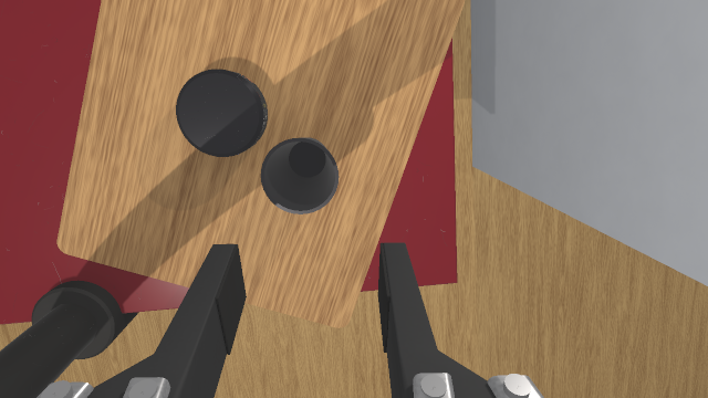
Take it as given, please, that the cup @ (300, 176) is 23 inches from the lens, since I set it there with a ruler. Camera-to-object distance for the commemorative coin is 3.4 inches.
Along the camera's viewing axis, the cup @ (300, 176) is 23 inches out.
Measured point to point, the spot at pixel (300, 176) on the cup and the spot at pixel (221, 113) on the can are 5.2 inches apart.
